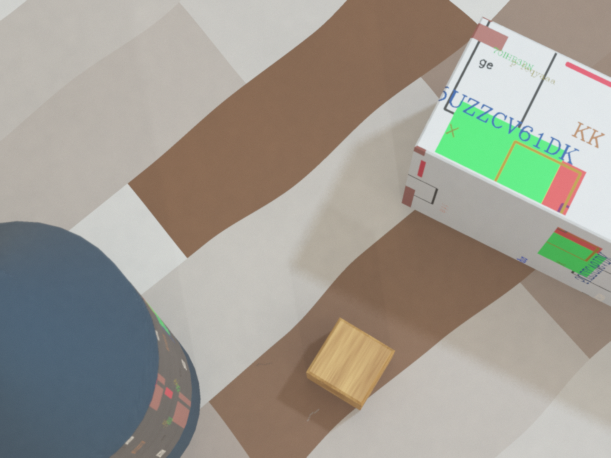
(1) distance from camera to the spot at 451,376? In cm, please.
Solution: 59.3cm.
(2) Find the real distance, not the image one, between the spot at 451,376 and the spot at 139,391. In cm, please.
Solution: 21cm.
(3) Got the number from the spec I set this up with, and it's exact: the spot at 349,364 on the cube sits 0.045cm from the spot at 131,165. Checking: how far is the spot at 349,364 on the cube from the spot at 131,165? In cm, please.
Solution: It looks closer to 13.3cm, so I'd double-check that 0.045cm.
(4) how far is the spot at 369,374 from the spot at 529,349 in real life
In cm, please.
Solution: 7.5cm.
